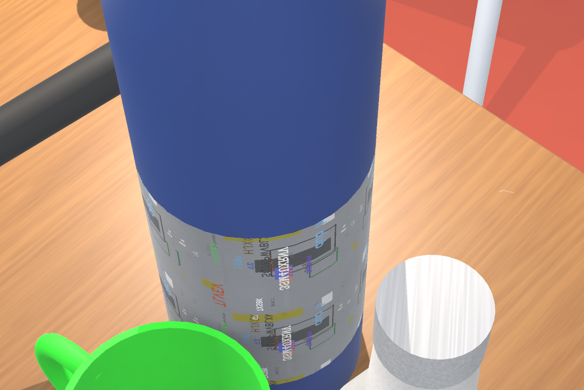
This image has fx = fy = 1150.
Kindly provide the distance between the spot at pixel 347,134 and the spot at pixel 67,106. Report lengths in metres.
0.162 metres.

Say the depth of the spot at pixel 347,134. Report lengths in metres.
0.367 metres.

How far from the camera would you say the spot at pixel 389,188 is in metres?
0.592 metres.

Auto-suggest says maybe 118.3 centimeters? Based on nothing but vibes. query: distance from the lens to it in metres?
0.592 metres.

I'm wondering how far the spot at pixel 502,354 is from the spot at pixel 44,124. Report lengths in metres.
0.233 metres.

